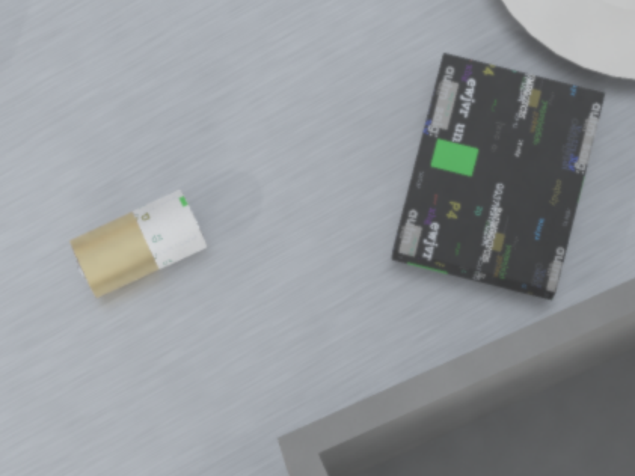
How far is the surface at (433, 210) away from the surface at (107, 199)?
13.6 cm
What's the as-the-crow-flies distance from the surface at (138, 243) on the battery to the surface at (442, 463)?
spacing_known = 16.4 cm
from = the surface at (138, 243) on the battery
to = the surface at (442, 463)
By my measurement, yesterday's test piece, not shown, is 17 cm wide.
16.4 cm
